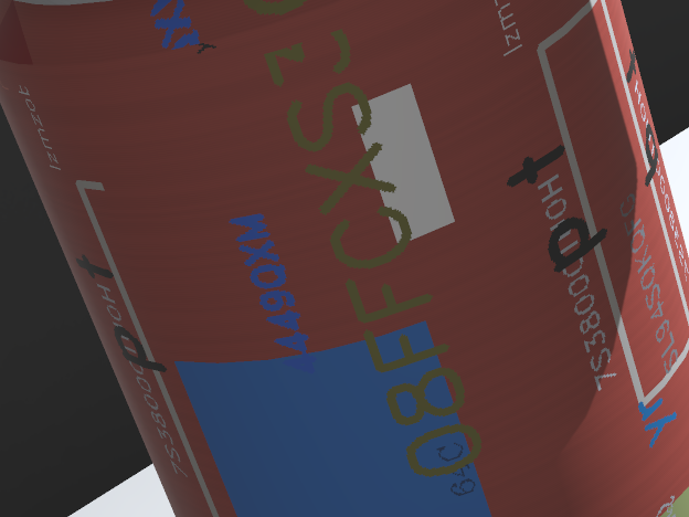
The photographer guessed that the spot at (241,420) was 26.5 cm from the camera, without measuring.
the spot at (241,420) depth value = 22.5 cm.
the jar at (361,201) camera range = 20.8 cm.
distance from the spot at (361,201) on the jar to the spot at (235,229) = 1.5 cm.
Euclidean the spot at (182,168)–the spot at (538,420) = 5.3 cm.
